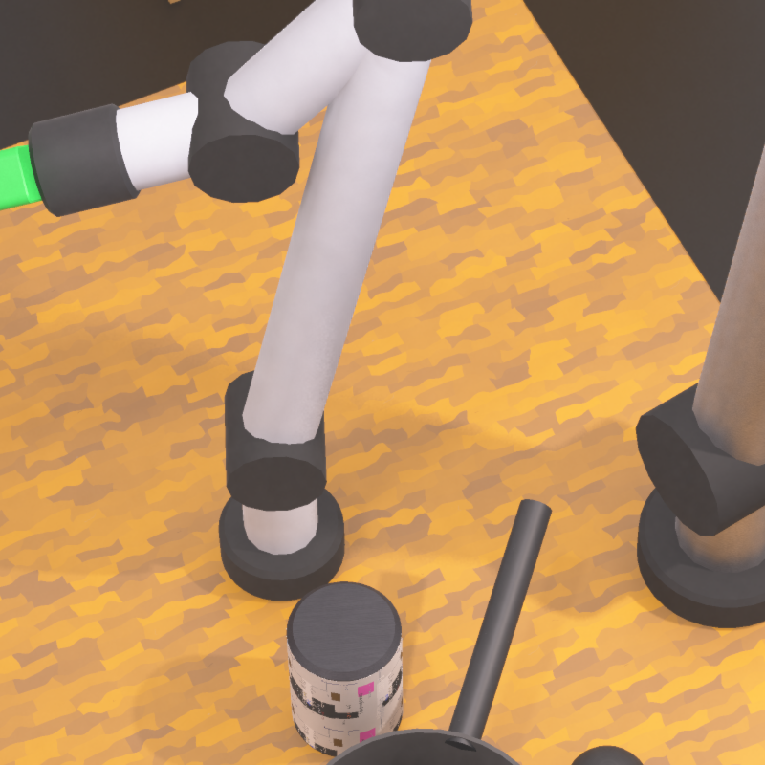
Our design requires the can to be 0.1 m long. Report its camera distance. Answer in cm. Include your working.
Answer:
Real size ≈ 11.3 cm
Opposite edges: (340, 581), (351, 745)
Size in the image = √((351 - 340)² + (745 - 581)²) = 164 px
Focal length ≈ 3600 px
Depth = focal length × real size / size in the image = 3600 × 11.3 / 164 = 248.0 cm
